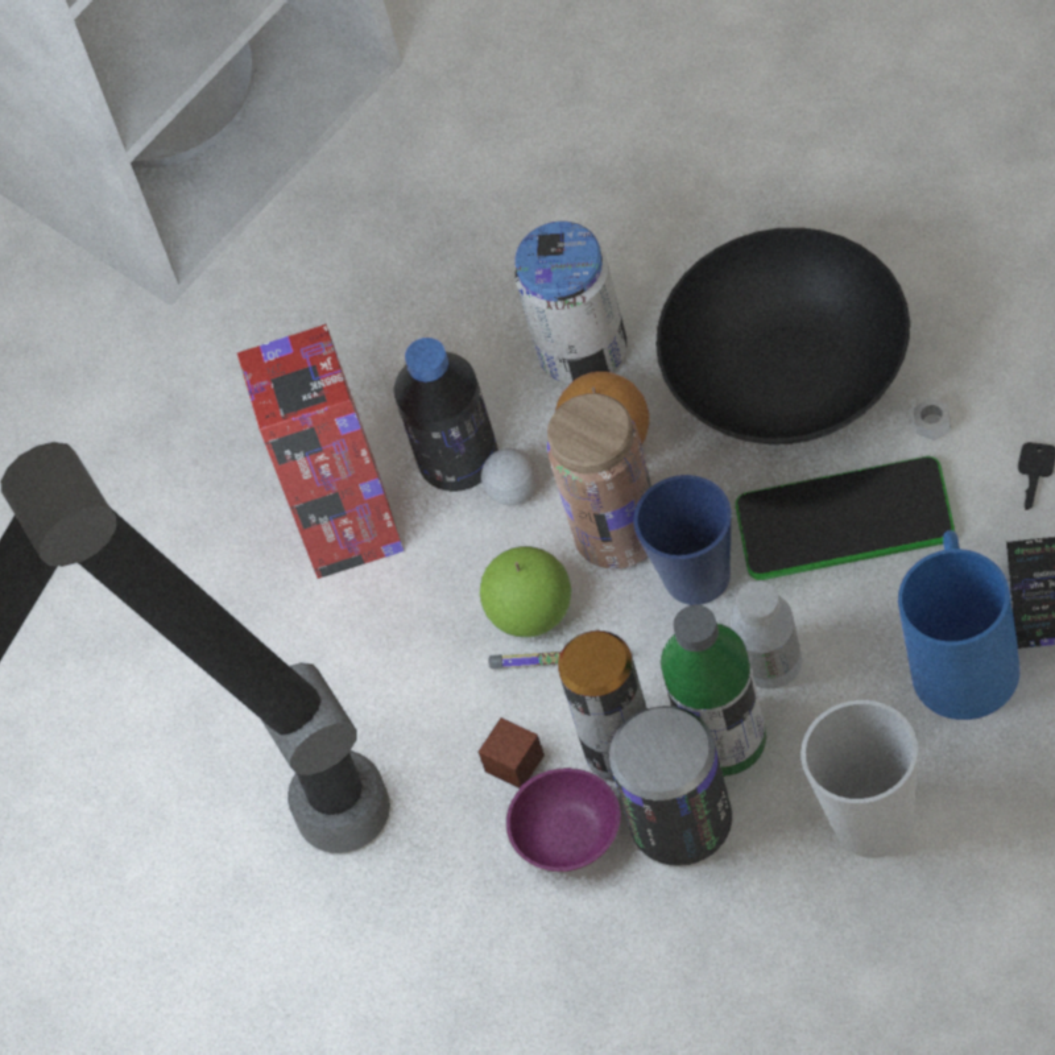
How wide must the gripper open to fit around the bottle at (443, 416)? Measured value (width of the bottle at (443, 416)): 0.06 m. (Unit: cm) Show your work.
True size = 6.0 cm (your figure)
Answer: 6.0 cm
